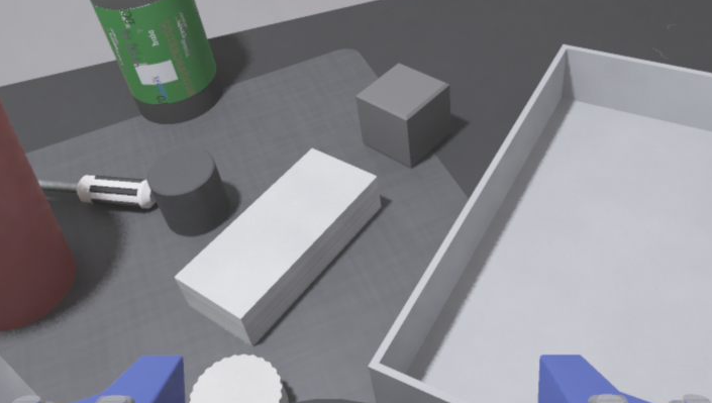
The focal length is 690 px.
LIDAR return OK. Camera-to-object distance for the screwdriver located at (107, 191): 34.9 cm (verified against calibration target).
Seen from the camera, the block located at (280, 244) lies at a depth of 30 cm.
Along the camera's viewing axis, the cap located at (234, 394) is 25.8 cm out.
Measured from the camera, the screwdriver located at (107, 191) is 34.9 cm away.
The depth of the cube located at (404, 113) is 33.1 cm.
